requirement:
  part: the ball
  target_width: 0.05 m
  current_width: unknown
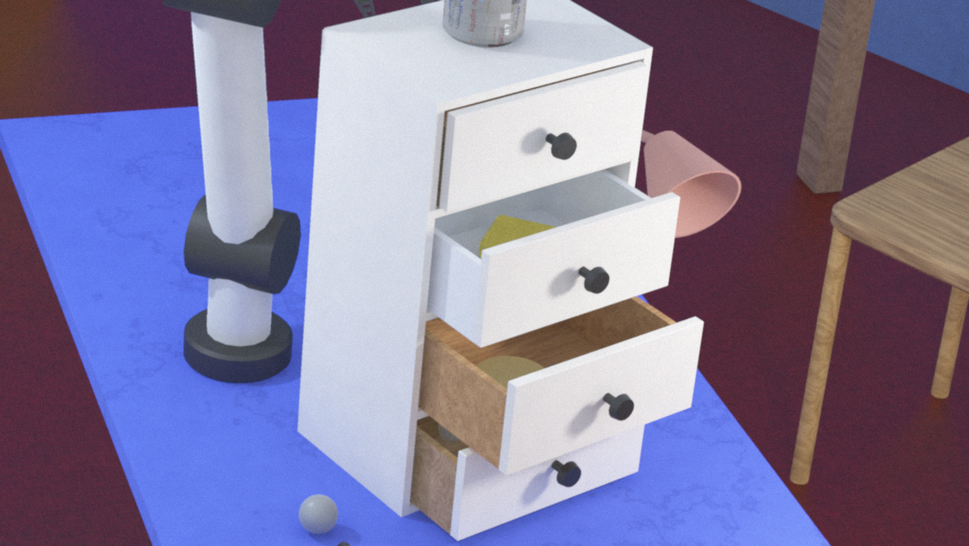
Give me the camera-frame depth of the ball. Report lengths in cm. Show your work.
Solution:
Actual span: about 3.9 cm
Opposite edges: (299, 514), (338, 514)
Apparent span = 338 - 299 = 39 px
Focal length: about 2600 px
Distance from the camera = focal length * actual span / apparent span = 2600 * 3.9 / 39 = 260.0 cm
